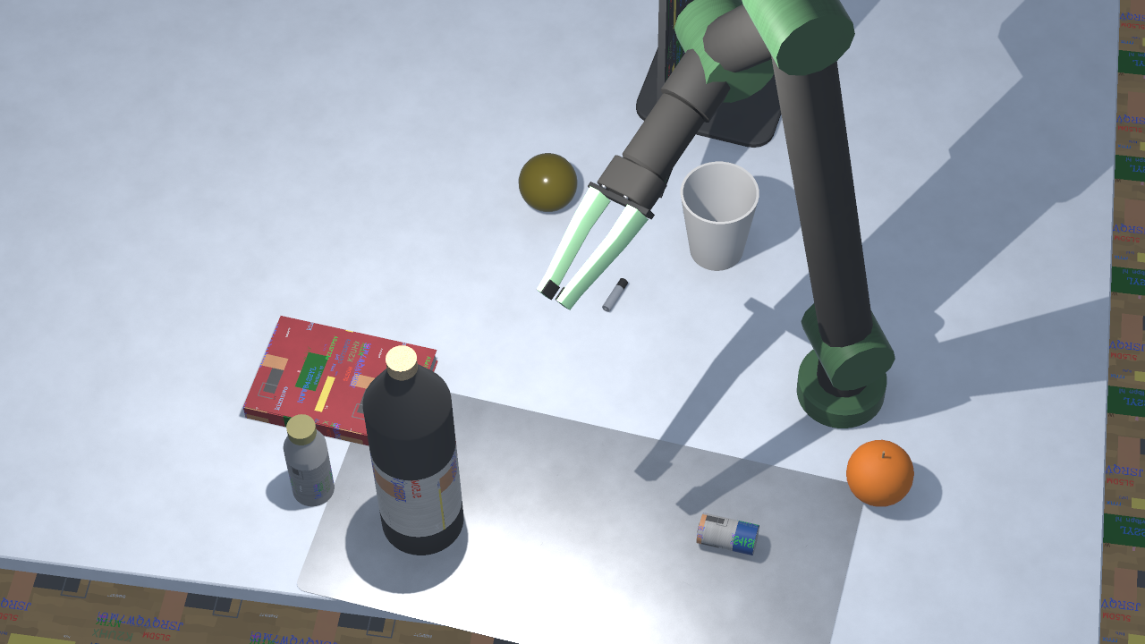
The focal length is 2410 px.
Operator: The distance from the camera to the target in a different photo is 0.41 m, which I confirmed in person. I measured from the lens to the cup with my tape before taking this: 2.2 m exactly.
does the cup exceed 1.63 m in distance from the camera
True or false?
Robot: true
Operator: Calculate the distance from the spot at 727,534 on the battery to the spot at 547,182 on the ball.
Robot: 0.38 m
